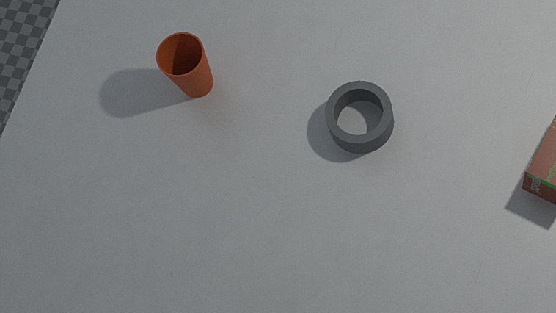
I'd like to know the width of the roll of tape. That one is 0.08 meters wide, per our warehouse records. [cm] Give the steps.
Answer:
Real size = 8.0 cm, as given
Answer: 8.0 cm
